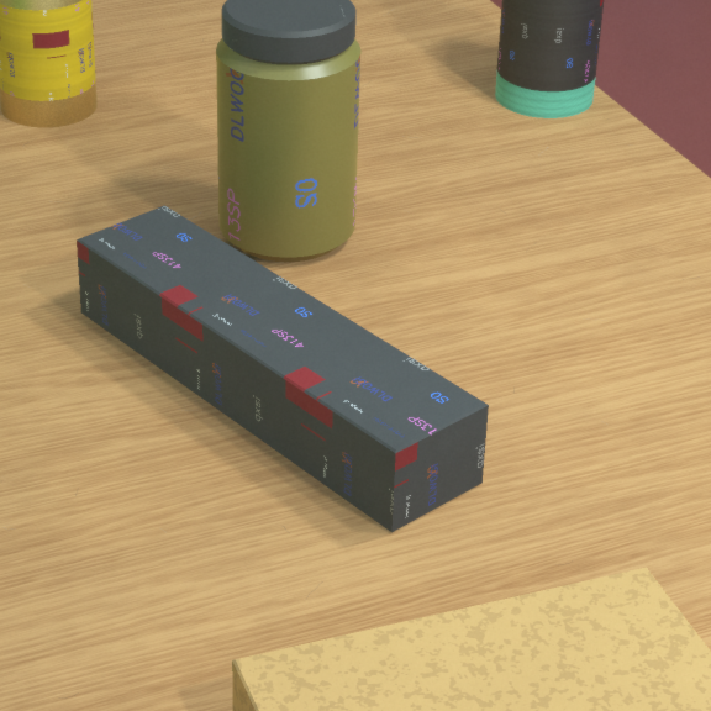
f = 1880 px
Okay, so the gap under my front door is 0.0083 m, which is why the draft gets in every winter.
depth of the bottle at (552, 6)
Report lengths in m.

0.944

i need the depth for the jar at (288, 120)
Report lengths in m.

0.805

